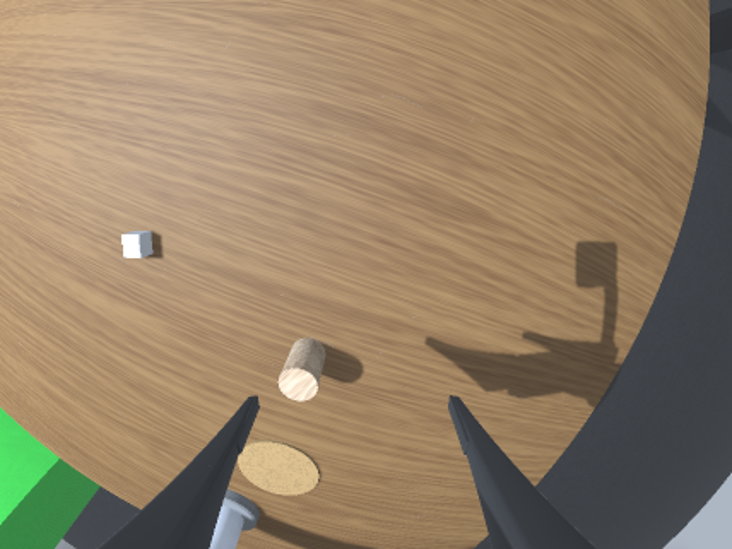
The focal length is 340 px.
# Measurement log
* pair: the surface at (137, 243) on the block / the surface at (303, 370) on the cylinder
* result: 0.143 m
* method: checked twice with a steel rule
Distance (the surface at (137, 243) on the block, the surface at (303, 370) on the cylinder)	0.143 m
